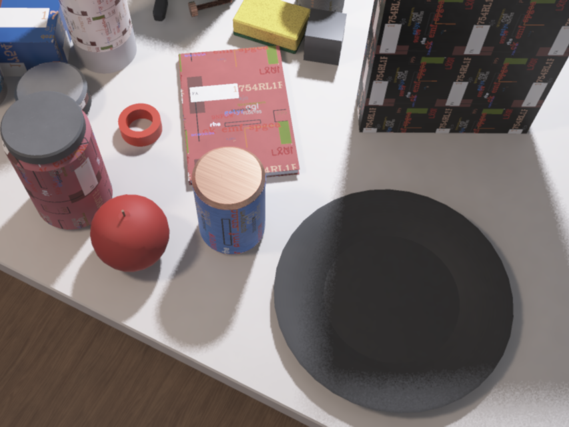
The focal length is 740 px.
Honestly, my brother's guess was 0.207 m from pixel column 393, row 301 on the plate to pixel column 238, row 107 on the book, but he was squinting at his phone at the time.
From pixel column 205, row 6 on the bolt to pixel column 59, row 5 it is 0.187 m.
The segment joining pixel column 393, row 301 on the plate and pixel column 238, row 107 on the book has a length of 0.302 m.
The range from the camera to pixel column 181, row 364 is 1.621 m.
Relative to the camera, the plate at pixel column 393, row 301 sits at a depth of 0.785 m.
